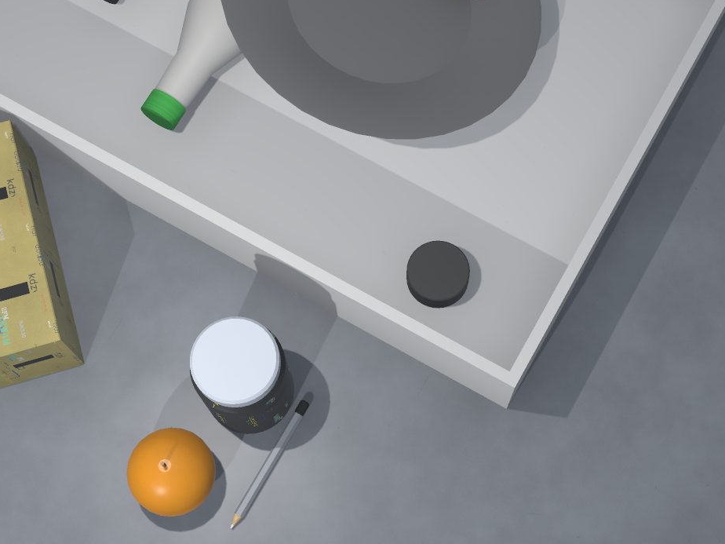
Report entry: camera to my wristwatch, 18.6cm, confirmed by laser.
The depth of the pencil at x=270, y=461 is 99.7cm.
